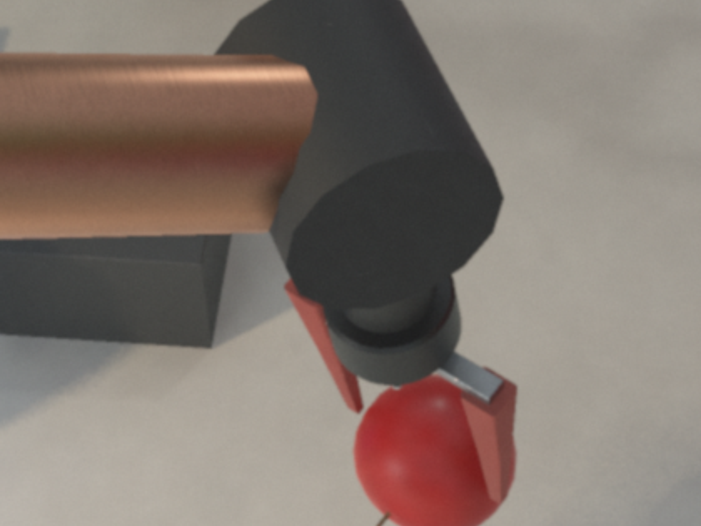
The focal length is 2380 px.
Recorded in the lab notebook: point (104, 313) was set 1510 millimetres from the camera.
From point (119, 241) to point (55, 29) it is 290 millimetres.
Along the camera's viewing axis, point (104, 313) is 1510 millimetres out.
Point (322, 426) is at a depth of 1490 millimetres.
